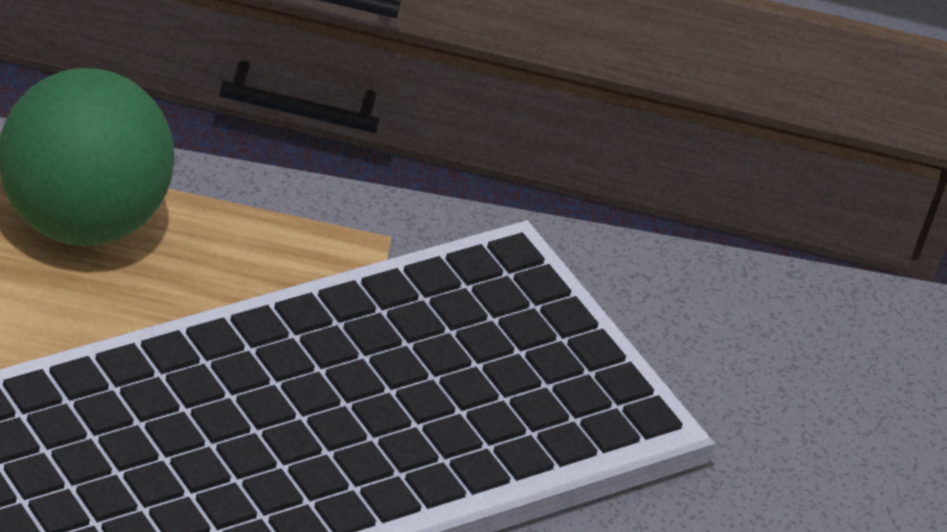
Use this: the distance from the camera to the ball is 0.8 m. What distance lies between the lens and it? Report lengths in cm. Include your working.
Distance: about 80.0 cm, as given
So the depth is 80.0 cm.
